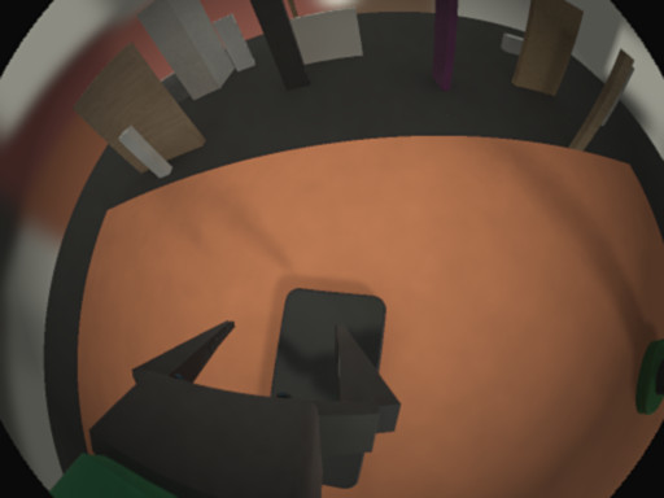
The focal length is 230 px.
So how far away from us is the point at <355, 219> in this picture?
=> 18.3 centimeters
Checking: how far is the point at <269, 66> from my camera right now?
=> 177.2 centimeters
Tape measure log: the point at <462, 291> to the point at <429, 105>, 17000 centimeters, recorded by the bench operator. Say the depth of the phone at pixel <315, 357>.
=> 14.1 centimeters
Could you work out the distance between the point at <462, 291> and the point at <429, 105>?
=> Roughly 140.2 centimeters. The 17000 centimeters figure must have the wrong number or unit.
